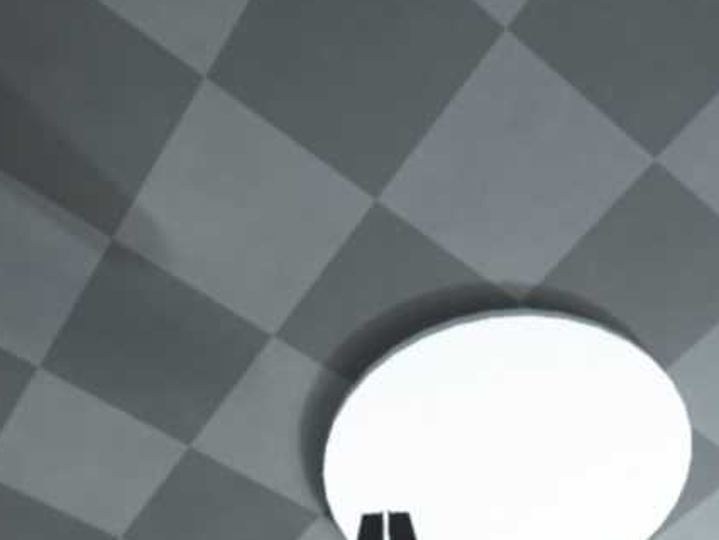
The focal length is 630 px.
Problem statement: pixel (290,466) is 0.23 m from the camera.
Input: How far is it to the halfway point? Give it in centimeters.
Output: 11.5 centimeters.
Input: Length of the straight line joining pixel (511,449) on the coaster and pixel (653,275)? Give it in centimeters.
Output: 7.7 centimeters.
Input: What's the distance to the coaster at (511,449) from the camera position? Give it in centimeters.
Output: 21.8 centimeters.
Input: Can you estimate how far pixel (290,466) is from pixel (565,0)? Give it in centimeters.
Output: 17.5 centimeters.
